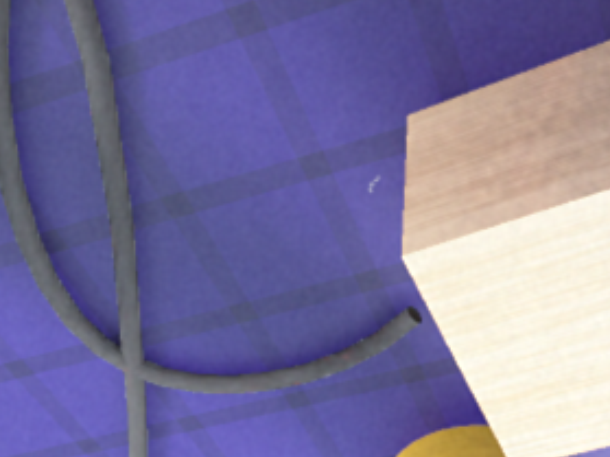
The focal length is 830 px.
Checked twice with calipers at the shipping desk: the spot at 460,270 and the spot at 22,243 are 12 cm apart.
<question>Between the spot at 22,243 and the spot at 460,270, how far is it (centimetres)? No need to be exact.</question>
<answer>12 cm</answer>
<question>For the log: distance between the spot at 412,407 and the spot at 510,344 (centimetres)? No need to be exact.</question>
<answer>about 9 cm</answer>
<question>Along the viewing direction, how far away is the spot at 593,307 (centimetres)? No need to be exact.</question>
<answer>about 15 cm</answer>
